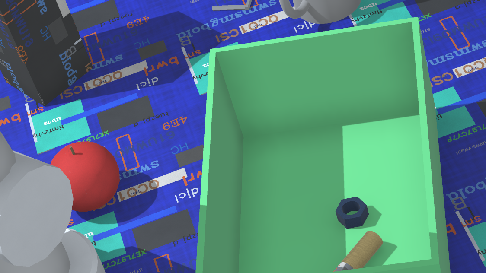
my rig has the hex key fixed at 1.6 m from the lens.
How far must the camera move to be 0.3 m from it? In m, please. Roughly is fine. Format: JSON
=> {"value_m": 1.3}
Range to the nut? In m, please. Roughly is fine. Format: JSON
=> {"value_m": 1.4}
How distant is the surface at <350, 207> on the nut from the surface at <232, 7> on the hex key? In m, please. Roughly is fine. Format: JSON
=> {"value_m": 0.3}
